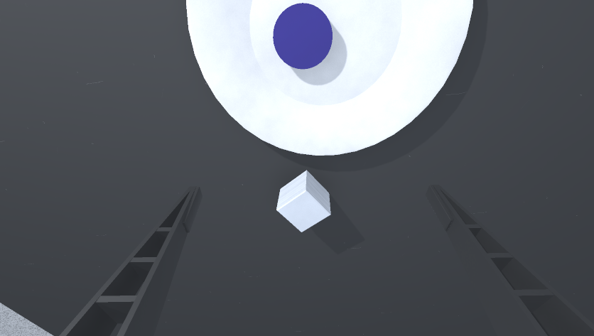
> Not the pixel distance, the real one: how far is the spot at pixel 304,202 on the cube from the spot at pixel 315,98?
Straight line: 0.125 metres.
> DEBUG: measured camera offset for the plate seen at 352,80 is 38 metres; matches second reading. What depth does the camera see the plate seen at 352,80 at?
38 metres can't be right. It looks like about 0.294 metres.
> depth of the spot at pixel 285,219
It's 0.407 metres away.
